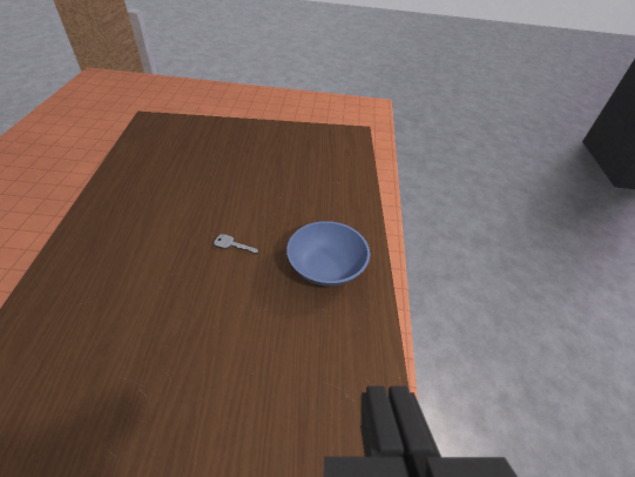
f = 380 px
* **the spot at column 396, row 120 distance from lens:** 249.5 cm.
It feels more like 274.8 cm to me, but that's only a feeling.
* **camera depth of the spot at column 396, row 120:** 249.5 cm.
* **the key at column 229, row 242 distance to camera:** 43.5 cm.
